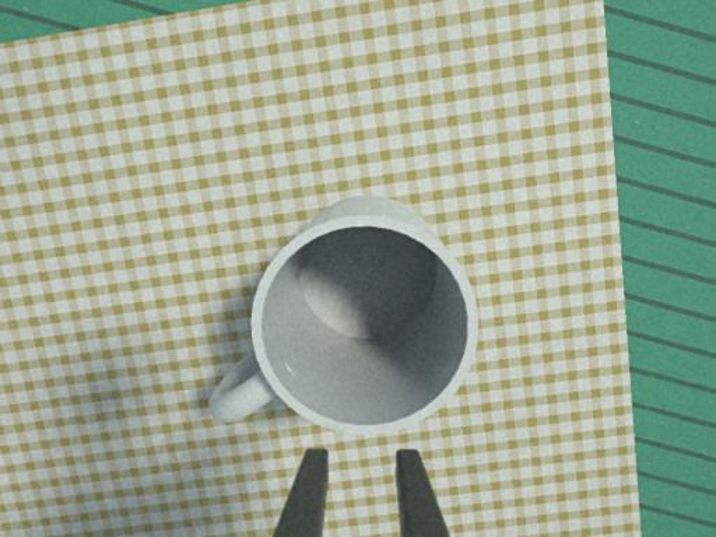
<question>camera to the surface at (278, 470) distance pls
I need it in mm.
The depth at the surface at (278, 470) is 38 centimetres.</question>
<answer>380 millimeters</answer>
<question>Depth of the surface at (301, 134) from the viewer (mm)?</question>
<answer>340 millimeters</answer>
